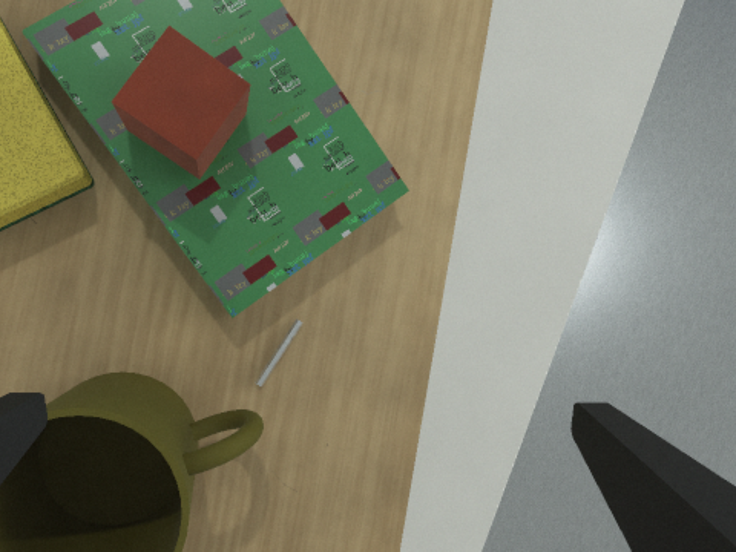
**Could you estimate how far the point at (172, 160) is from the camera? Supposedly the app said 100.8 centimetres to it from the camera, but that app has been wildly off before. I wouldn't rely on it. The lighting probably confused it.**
29.6 centimetres

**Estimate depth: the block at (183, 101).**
25.8 centimetres

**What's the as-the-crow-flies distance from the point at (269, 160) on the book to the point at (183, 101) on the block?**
6.5 centimetres

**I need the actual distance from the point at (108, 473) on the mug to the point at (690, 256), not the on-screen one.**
159.7 centimetres

